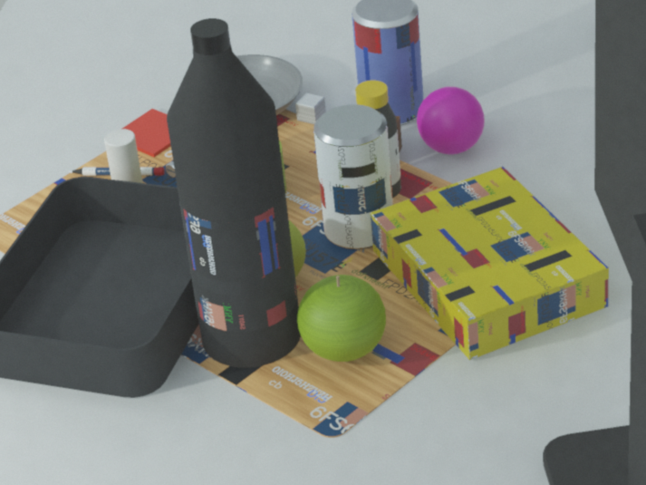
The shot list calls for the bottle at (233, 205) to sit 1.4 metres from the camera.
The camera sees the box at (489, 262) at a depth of 1.6 metres.
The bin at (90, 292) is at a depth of 1.7 metres.
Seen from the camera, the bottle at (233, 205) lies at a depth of 1.5 metres.
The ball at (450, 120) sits 1.8 metres from the camera.
